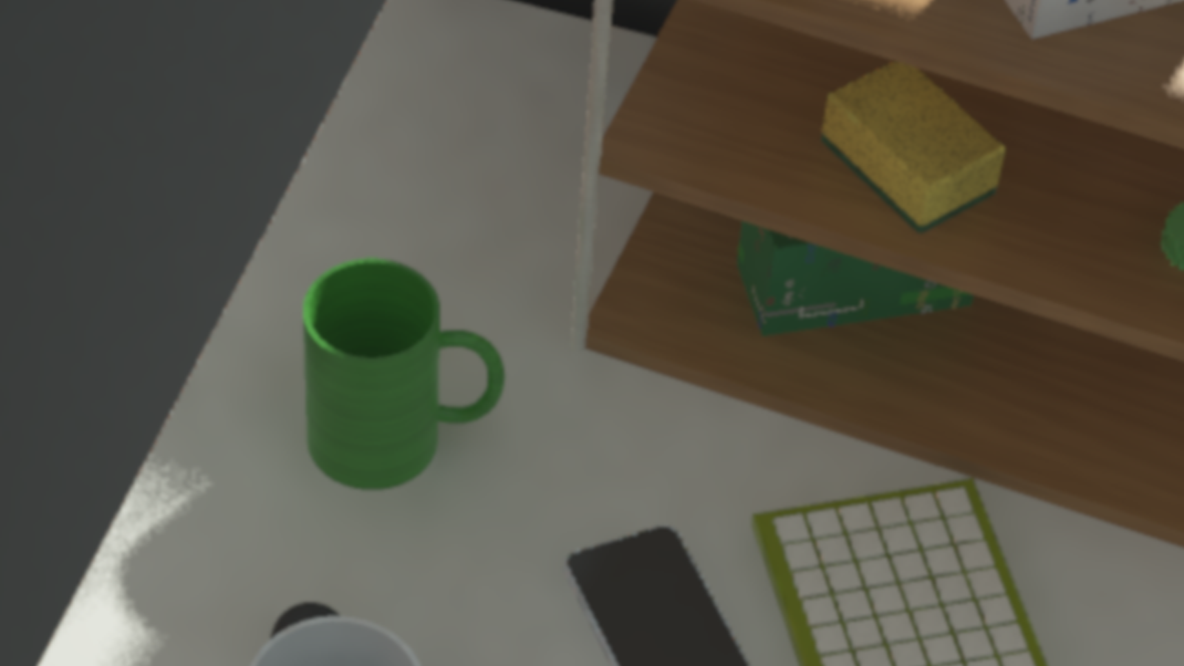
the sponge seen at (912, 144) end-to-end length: 0.1 m
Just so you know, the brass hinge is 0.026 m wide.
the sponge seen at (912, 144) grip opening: 0.06 m
